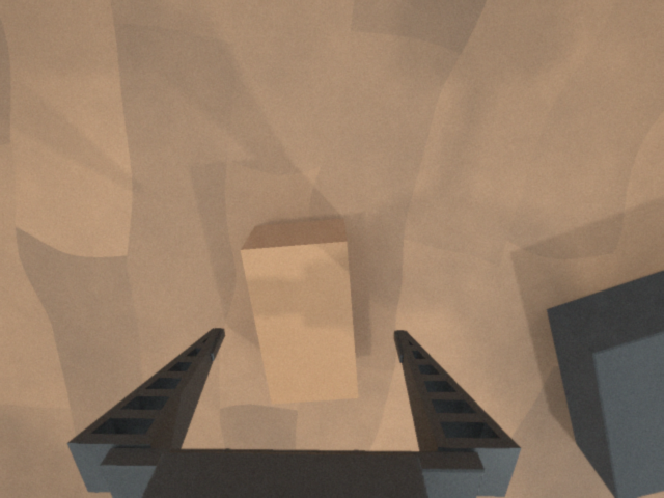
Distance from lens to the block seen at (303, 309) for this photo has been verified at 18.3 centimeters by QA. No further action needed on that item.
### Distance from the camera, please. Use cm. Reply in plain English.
According to the information above, 18.3 centimetres.

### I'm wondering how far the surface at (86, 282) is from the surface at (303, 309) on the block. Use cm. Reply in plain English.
Straight line: 14.2 centimetres.

